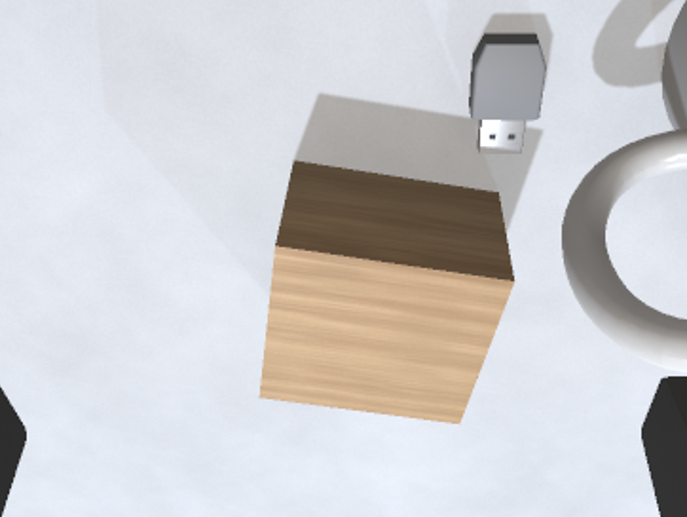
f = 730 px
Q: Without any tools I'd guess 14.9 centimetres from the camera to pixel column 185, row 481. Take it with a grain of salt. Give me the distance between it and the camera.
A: 32.9 centimetres
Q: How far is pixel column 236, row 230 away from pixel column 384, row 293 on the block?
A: 6.4 centimetres
